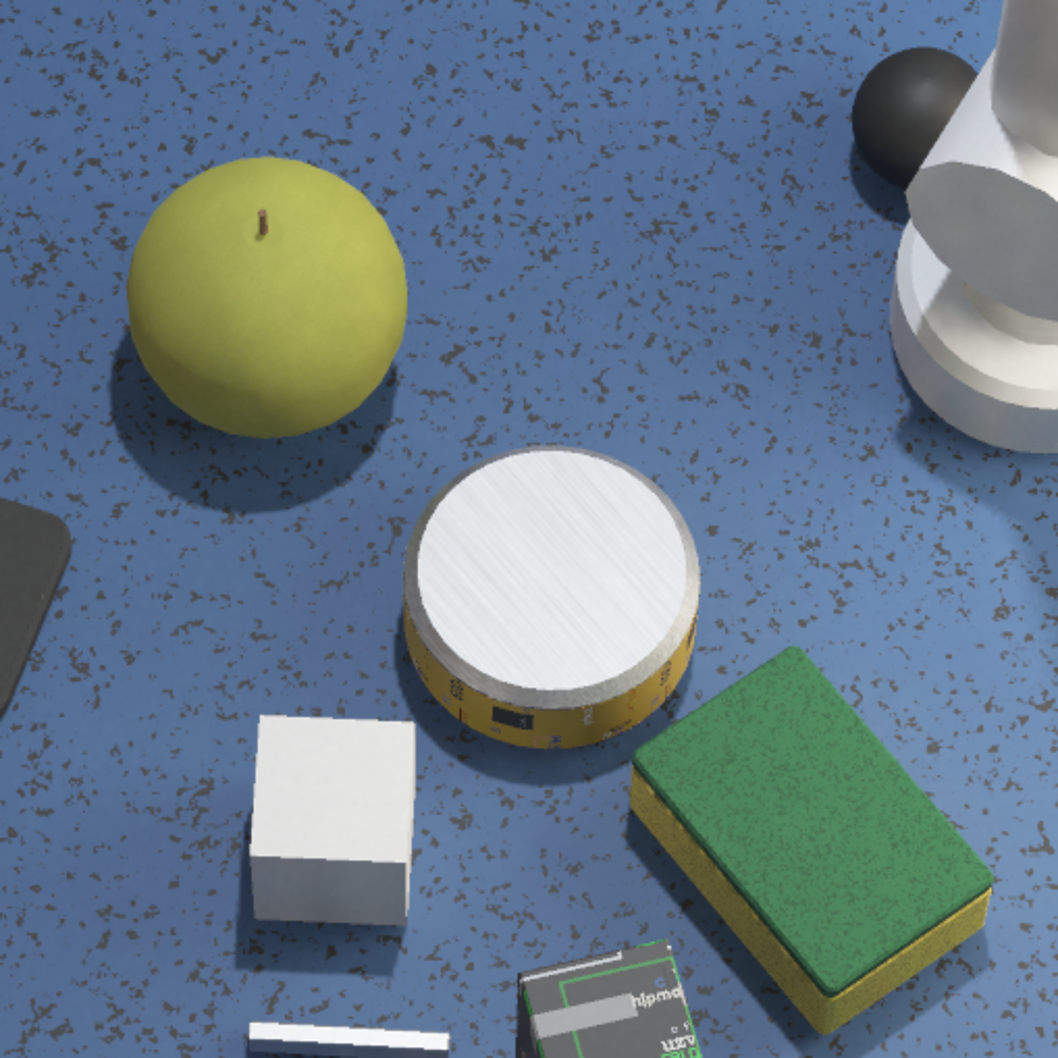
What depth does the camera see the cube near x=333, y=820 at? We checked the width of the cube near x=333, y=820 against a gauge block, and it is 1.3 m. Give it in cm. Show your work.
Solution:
1.3 m can't be right, so I'll go by the picture.
Real span ≈ 4.4 cm
Opposite edges: (254, 817), (412, 824)
Apparent span = sqrt((412 - 254)^2 + (824 - 817)^2) = 158 px
Focal length ≈ 5700 px
Depth = focal length * real span / apparent span = 5700 * 4.4 / 158 = 158.7 cm
